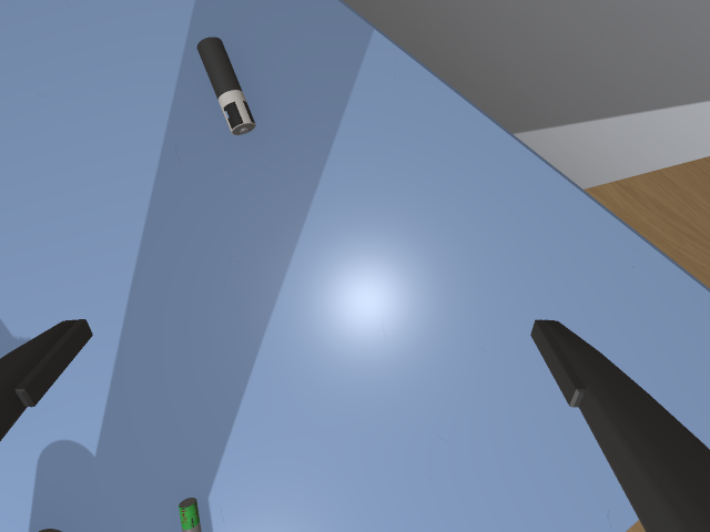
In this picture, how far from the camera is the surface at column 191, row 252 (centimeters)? Roughly 24.3 cm from the viewpoint.
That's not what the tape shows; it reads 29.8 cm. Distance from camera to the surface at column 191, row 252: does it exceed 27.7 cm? yes
